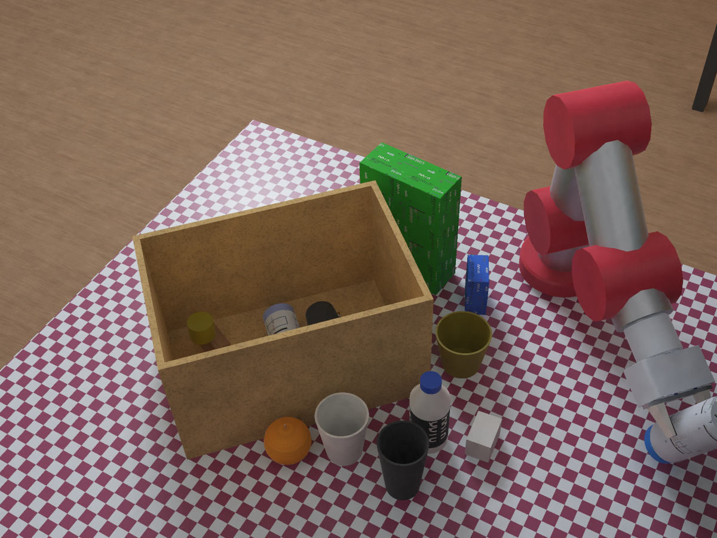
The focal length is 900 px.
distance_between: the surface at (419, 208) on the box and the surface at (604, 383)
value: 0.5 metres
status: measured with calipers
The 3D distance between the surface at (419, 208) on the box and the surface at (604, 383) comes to 0.5 metres.
